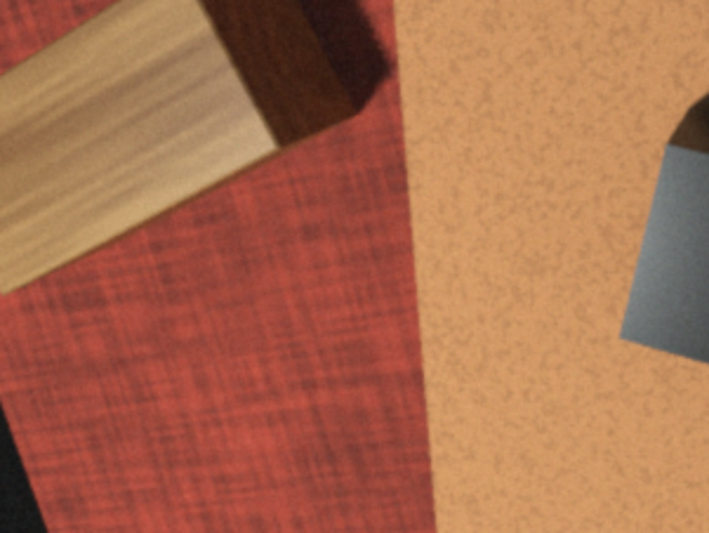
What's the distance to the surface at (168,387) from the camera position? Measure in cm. 33 cm.
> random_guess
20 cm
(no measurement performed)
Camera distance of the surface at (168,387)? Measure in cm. 33 cm.
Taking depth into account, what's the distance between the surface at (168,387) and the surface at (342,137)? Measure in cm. 9.9 cm.
